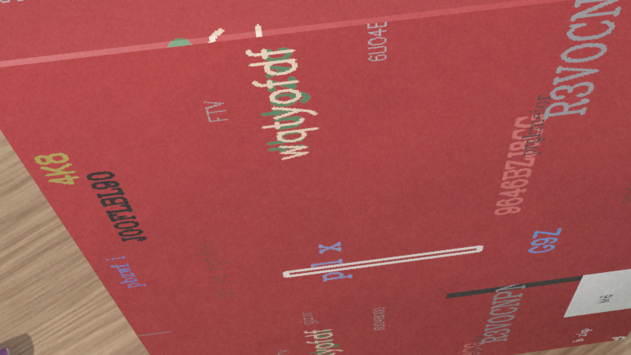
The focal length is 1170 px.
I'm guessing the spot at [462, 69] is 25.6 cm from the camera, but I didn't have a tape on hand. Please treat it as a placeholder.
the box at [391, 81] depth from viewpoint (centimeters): 24.5
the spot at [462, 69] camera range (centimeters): 24.3
